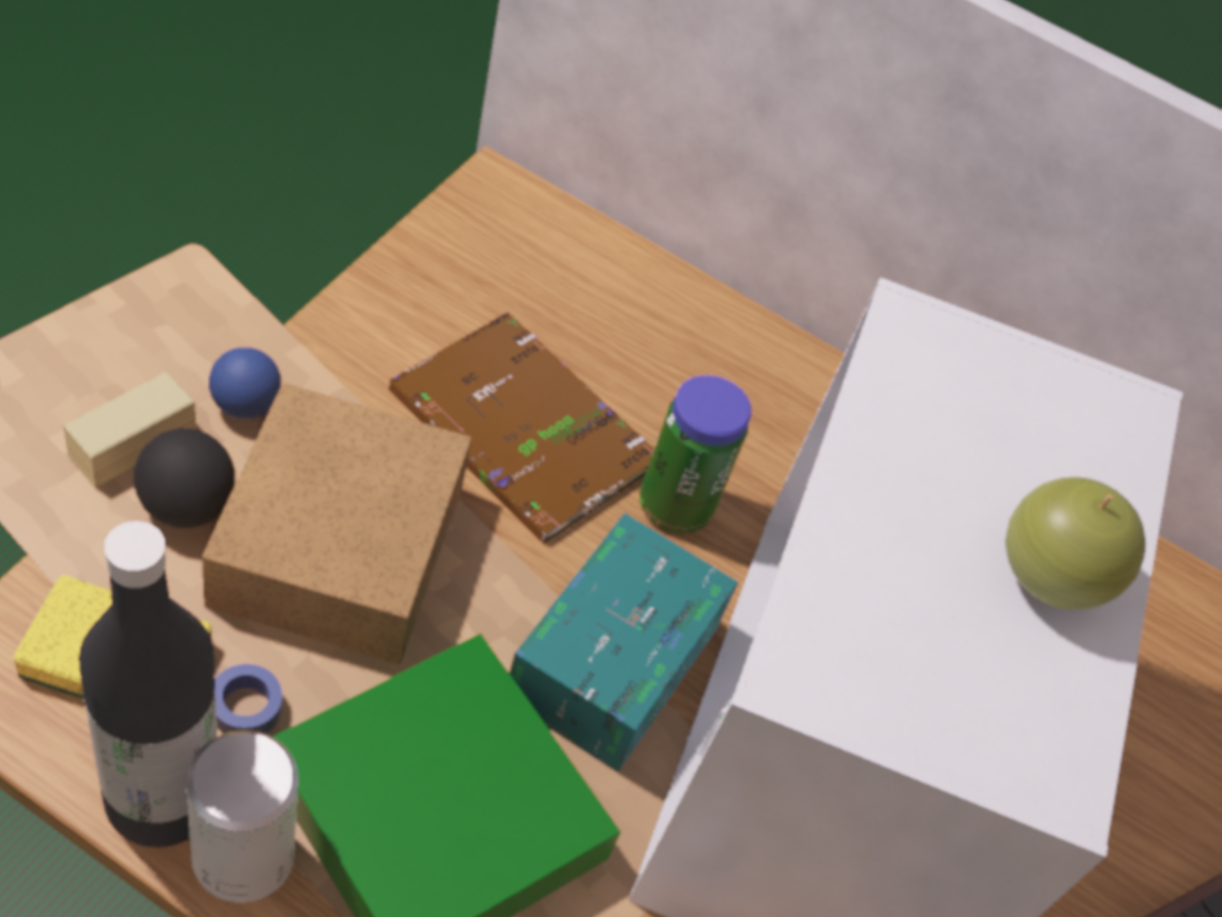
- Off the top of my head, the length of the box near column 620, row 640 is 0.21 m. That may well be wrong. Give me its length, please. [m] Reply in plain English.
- 0.164 m.
